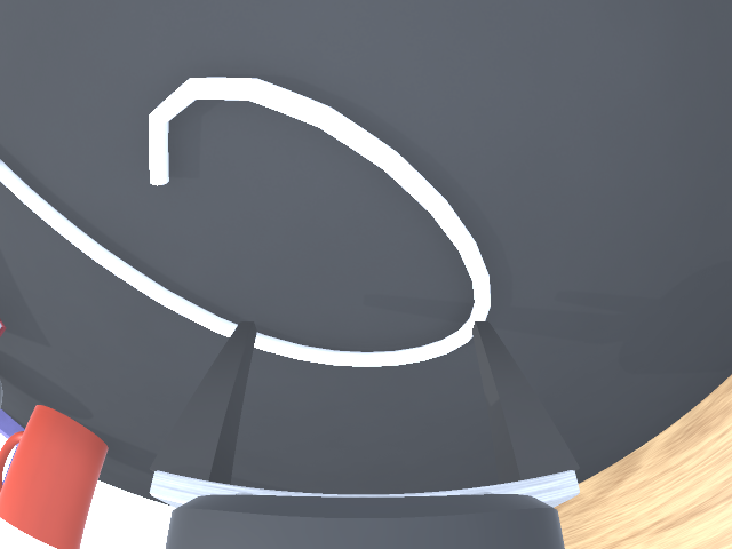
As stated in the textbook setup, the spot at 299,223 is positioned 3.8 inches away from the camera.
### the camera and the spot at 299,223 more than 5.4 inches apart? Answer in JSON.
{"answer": false}

